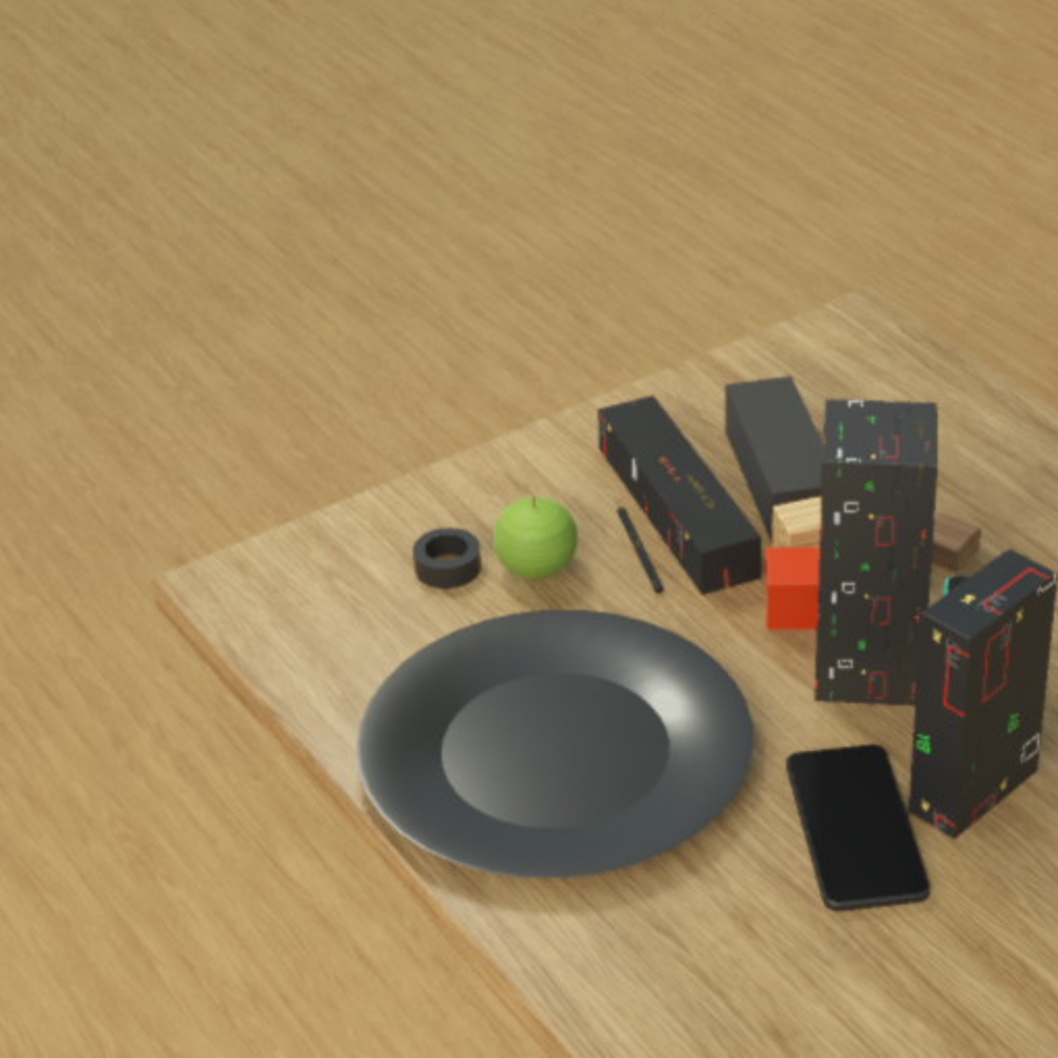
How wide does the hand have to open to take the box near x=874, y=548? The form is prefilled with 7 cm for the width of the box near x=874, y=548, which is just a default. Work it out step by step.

Distance ≈ 161.2 cm
Opposite edges: (821, 550), (931, 554)
Size in the image = √((931 − 821)² + (554 − 550)²) = 110 px
Focal length ≈ 2440 px
Actual size = distance × size in the image ÷ focal length = 161.2 × 110 ÷ 2440 = 7.3 cm
